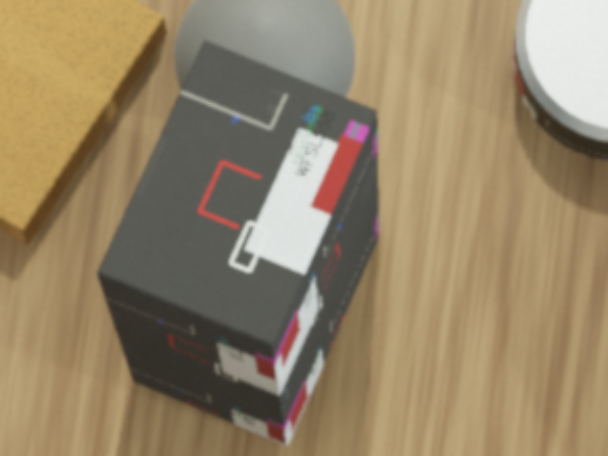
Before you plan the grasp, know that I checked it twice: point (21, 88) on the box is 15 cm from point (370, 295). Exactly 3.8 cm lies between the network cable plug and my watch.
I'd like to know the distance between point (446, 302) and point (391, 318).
around 2.1 cm
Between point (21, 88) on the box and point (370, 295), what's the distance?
15 cm
